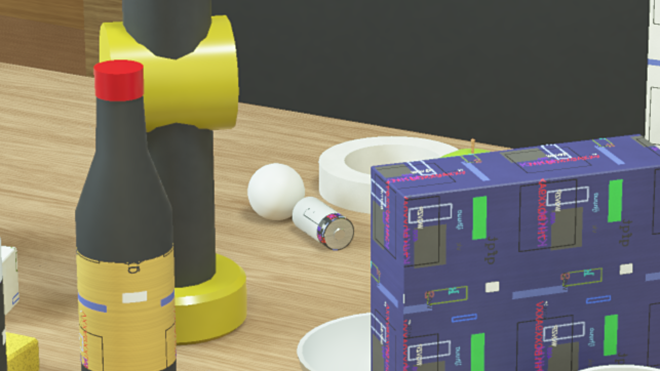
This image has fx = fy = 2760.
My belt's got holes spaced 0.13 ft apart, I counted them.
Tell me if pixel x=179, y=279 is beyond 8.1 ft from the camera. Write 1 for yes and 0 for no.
0
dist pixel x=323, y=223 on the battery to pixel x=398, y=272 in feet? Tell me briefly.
The distance is about 1.5 ft.
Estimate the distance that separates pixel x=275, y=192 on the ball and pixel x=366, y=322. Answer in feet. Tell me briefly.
I'd say 0.9 ft.
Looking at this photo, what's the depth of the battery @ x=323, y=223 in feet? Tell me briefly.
Approximately 6.6 ft.
